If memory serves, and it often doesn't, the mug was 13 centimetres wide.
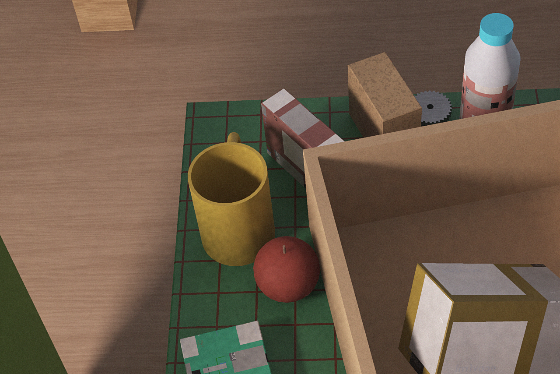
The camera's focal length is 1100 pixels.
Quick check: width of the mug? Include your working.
Distance from the camera: about 99.2 cm
Edge pixels: (194, 208), (269, 191)
Size in the image = sqrt((269 - 194)^2 + (208 - 191)^2) = 77 px
Actual size = distance from the camera * size in the image / focal length = 99.2 * 77 / 1100 = 6.9 cm
